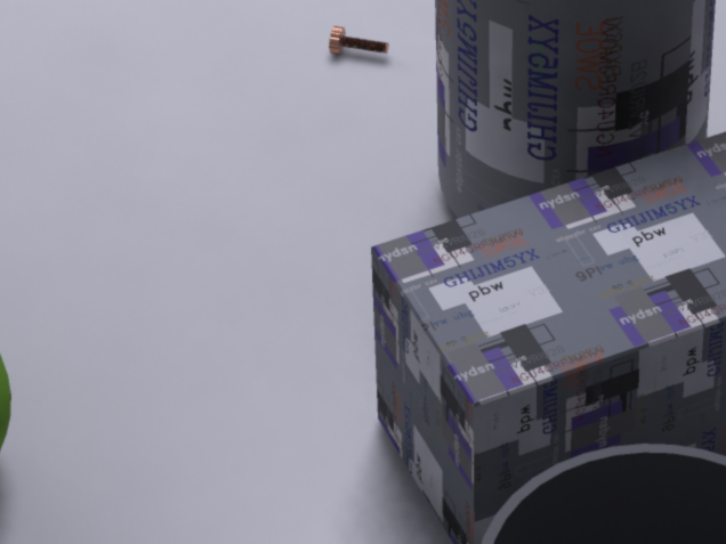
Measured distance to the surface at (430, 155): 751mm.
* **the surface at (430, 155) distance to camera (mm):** 751
